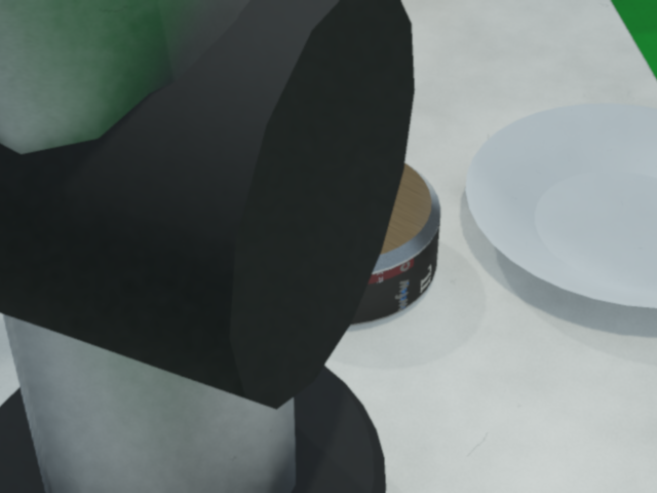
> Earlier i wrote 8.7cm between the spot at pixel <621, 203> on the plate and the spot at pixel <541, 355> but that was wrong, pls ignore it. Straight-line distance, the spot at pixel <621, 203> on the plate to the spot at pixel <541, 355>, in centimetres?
10.3
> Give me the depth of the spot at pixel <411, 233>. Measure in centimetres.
47.4
